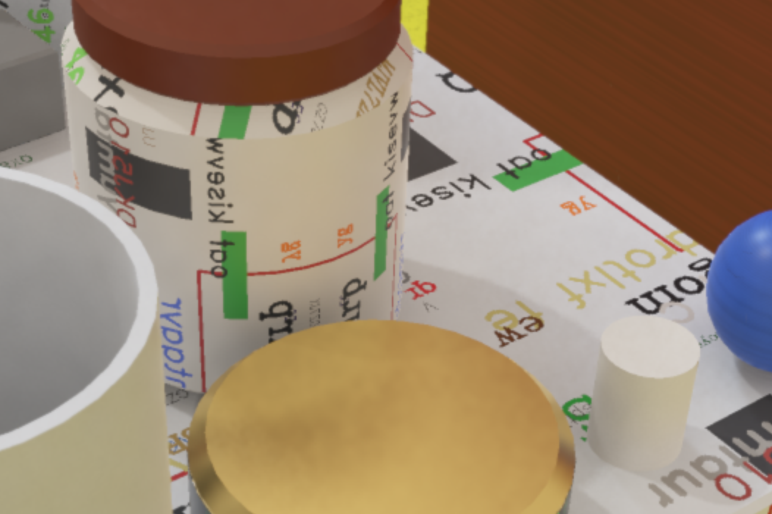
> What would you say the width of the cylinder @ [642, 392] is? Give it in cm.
2.3
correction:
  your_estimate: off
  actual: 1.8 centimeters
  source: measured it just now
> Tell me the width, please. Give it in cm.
1.8
